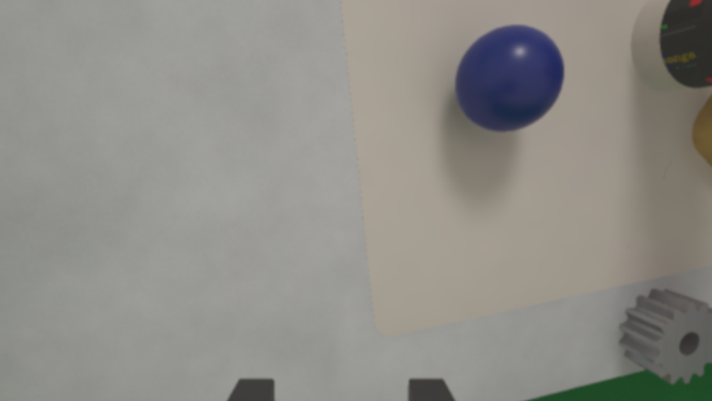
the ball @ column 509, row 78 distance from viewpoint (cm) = 15
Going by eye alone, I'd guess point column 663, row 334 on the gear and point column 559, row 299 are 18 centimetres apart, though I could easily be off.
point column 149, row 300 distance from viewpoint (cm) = 16.6
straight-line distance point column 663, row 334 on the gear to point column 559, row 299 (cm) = 5.6
